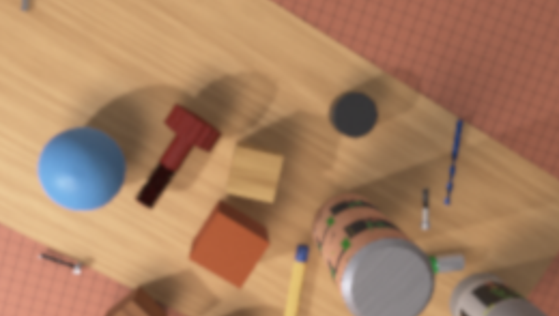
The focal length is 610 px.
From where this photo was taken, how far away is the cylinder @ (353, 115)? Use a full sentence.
The depth of the cylinder @ (353, 115) is 0.428 metres.
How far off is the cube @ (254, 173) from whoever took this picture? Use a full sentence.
The cube @ (254, 173) is at a depth of 0.418 metres.
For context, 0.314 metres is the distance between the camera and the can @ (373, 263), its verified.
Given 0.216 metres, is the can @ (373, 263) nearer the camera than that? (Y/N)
N
